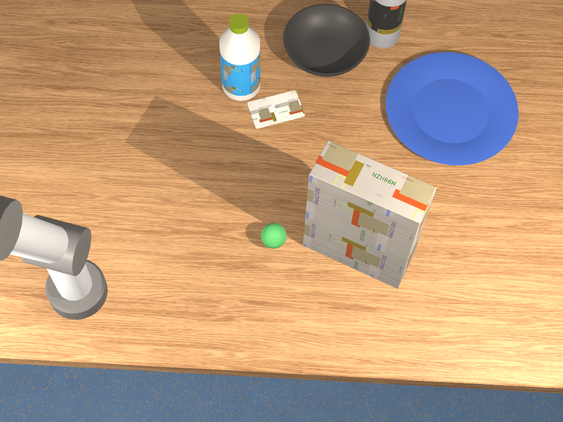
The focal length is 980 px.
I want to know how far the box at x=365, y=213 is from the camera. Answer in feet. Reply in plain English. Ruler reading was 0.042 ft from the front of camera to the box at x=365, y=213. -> I think there's been a mix-up: it looks like 4.4 ft, not 0.042 ft.
